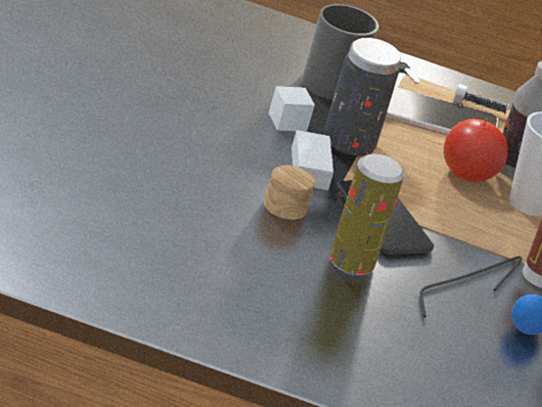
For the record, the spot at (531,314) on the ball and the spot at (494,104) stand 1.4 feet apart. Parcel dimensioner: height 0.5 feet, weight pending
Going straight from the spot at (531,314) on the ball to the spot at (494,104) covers 1.4 feet.
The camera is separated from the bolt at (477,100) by 7.8 feet.
